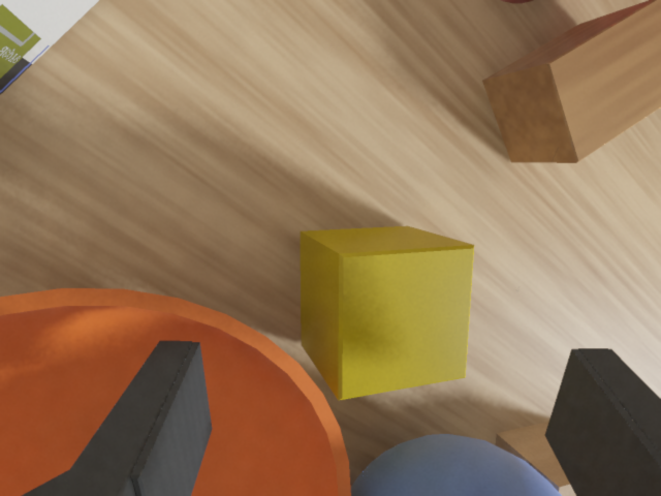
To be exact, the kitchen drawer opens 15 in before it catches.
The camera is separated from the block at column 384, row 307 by 3.6 in.
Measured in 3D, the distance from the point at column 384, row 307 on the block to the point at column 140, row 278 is 2.3 in.
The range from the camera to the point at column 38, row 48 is 3.4 in.
